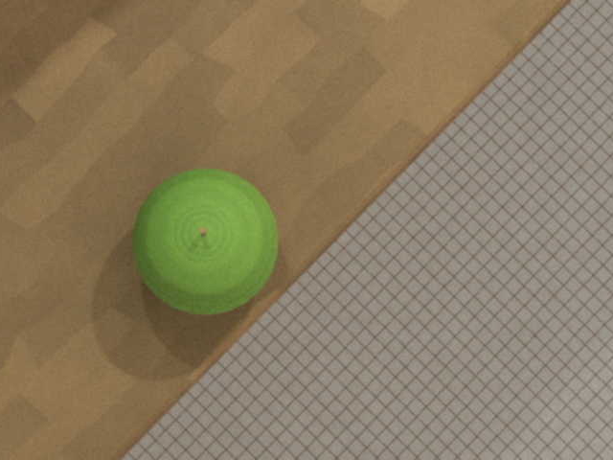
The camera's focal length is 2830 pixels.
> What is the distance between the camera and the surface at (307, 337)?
7.2 ft
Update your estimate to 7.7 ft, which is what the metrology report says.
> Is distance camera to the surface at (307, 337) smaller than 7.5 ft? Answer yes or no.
No
